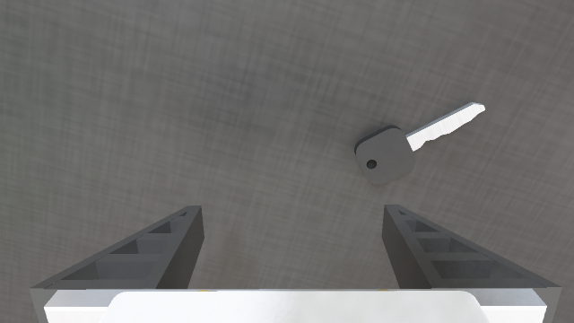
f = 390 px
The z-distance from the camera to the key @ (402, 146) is 14.7 cm.
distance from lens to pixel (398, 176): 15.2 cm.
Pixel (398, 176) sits 15.2 cm from the camera.
